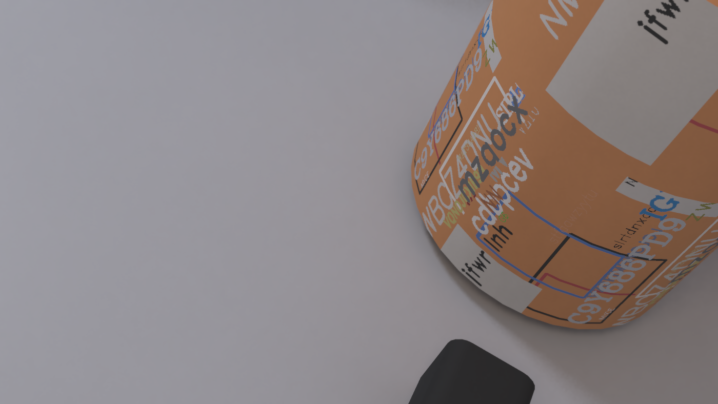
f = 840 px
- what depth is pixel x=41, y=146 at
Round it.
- roughly 22 centimetres
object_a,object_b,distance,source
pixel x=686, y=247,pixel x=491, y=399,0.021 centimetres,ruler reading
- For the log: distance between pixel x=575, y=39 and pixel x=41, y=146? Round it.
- roughly 14 centimetres
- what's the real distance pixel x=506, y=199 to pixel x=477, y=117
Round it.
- roughly 2 centimetres
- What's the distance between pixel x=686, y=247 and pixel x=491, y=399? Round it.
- I think there's been a mix-up: it looks like 6 centimetres, not 0.021 centimetres.
